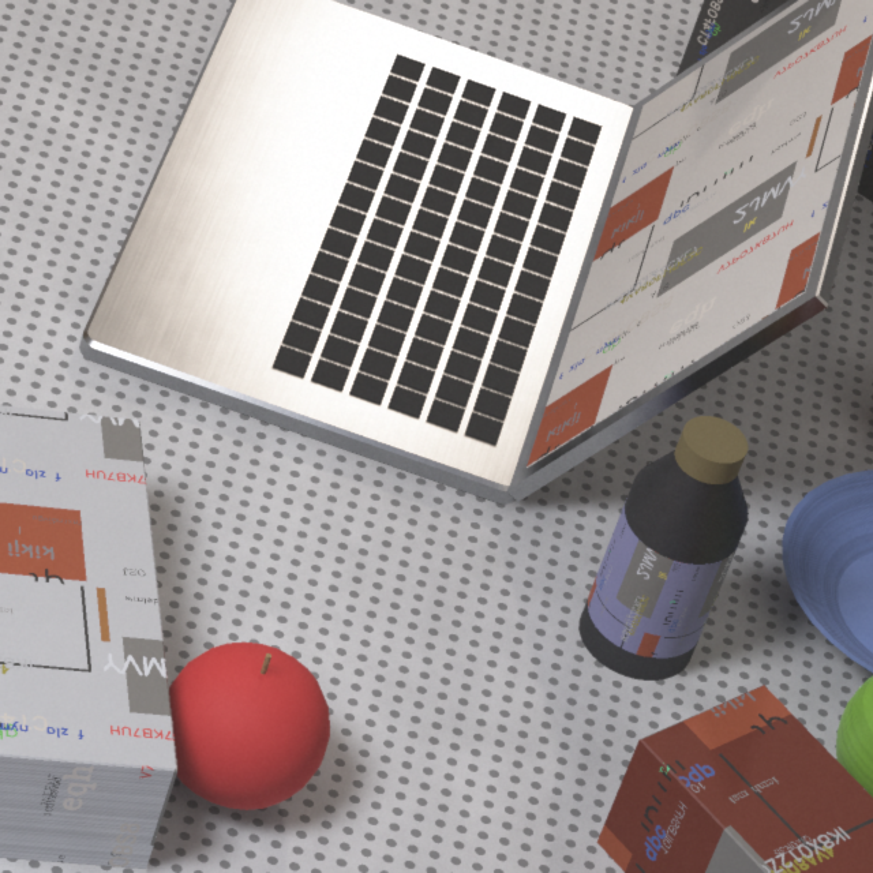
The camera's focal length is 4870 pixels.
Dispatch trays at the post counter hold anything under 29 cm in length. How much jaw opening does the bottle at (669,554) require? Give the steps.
Depth: about 216.9 cm
Edges: (617, 525), (727, 569)
Span in pixels = sqrt((727 - 617)^2 + (569 - 525)^2) = 118 px
True span = depth * span in pixels / focal length = 216.9 * 118 / 4870 = 5.3 cm
